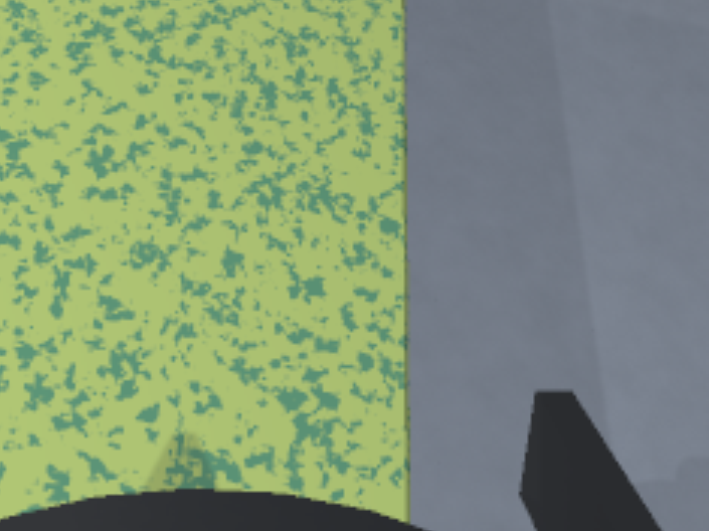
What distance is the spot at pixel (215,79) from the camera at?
294 mm

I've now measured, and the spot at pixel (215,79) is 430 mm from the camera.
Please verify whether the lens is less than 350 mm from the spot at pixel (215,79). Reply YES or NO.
NO

